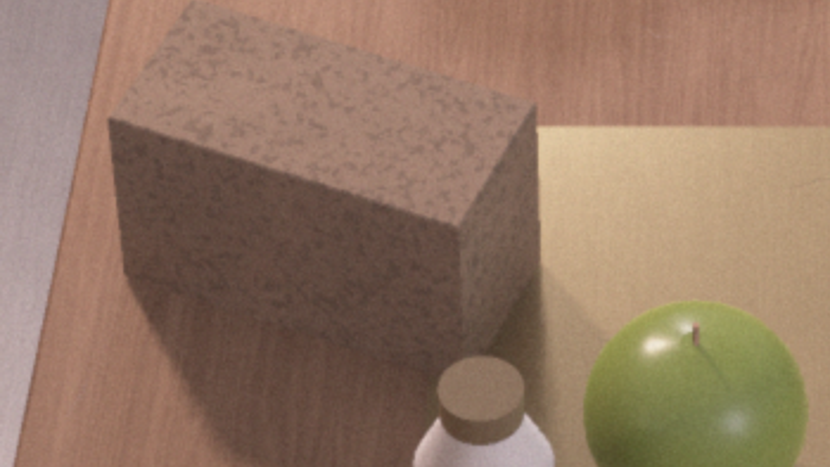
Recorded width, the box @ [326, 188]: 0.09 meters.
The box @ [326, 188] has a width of 0.09 meters.
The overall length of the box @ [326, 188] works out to 0.14 meters.
